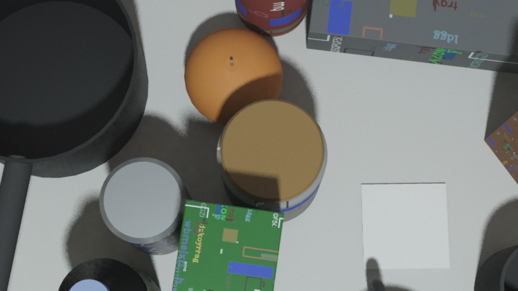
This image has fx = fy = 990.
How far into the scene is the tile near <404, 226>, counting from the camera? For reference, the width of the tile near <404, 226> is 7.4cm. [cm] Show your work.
Actual size: about 7.4 cm (given)
Opposite edges: (362, 227), (447, 225)
Apparent size = sqrt((447 - 362)^2 + (227 - 225)^2) = 85 px
Depth = focal length * actual size / apparent size = 990 * 7.4 / 85 = 86.2 cm
